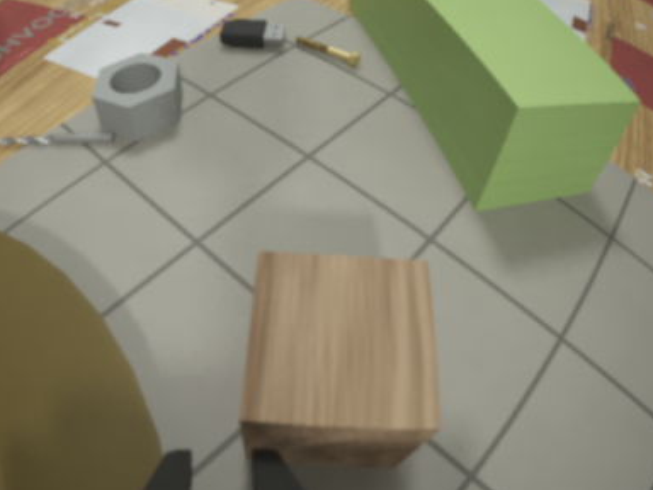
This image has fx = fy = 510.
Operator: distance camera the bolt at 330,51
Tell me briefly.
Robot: 21.5 cm, roughly.
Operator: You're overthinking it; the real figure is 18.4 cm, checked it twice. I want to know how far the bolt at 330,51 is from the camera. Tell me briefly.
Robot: You said it's 18.4 cm.
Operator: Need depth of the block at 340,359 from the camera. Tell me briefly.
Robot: The camera is 8.2 cm from the block at 340,359.
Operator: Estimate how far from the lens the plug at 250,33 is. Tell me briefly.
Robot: The camera is 18.2 cm from the plug at 250,33.
